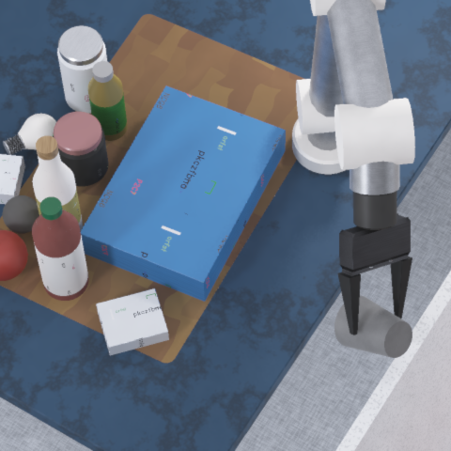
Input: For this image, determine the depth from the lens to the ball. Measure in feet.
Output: 8.5 feet
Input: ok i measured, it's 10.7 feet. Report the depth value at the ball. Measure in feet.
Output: 10.7 feet
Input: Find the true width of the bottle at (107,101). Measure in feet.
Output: 0.2 feet
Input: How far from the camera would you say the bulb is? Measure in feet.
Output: 11 feet
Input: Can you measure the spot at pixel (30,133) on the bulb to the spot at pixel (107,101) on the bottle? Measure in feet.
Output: 0.6 feet
